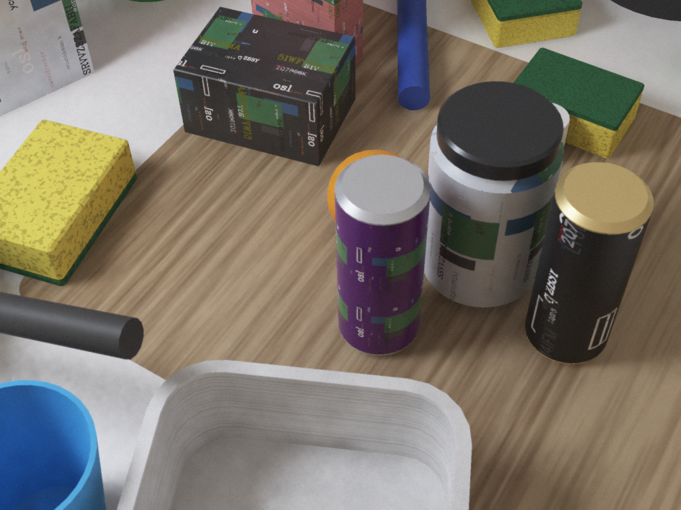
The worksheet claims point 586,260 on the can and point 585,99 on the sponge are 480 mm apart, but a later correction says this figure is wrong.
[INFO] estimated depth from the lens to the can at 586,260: 537 mm.
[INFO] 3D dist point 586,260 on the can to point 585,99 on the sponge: 228 mm.
